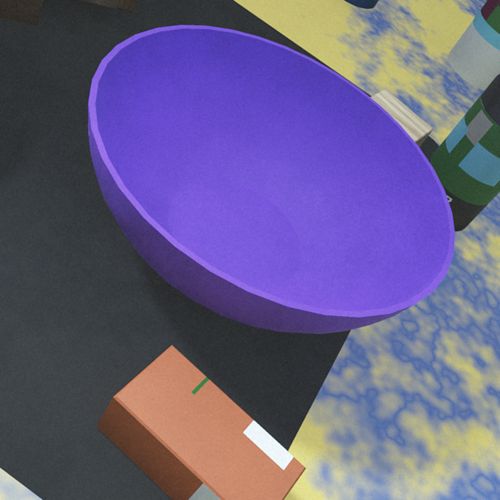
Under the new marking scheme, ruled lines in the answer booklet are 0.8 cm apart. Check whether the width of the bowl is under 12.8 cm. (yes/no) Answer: No.
